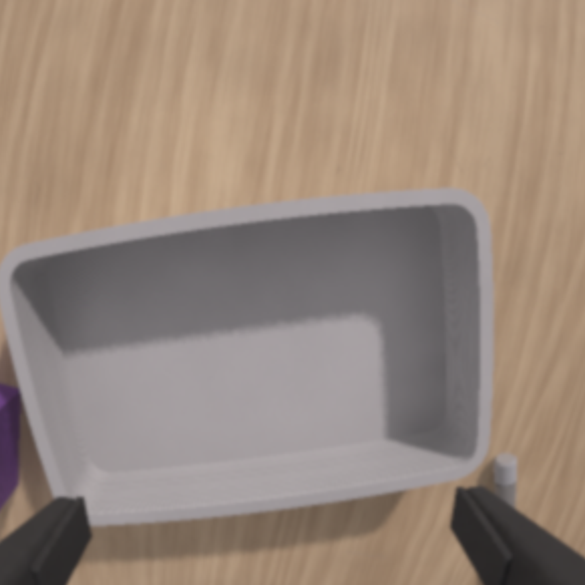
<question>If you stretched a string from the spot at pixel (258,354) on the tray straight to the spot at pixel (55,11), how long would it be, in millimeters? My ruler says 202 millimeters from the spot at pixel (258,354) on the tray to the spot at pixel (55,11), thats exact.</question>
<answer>202 millimeters</answer>
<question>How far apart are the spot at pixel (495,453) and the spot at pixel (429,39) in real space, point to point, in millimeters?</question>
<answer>228 millimeters</answer>
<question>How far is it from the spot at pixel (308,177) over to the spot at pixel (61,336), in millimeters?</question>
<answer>141 millimeters</answer>
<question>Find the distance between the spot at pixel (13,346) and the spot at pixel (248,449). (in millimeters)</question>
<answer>126 millimeters</answer>
